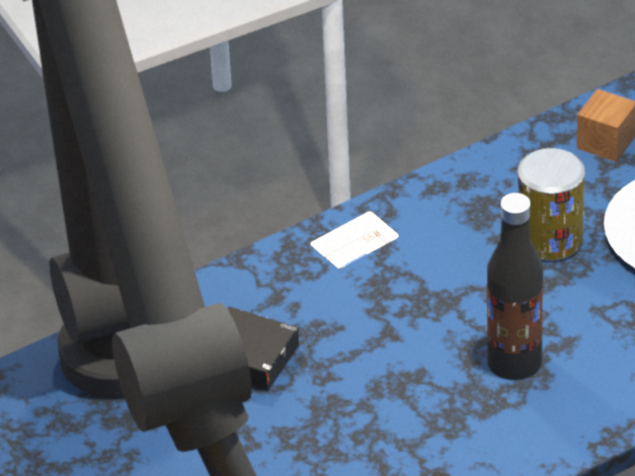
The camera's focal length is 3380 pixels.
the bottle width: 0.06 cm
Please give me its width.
0.06 cm can't be right. It looks like about 0.06 metres.
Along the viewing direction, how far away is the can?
roughly 3.73 metres
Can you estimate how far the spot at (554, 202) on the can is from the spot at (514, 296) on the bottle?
roughly 0.19 metres
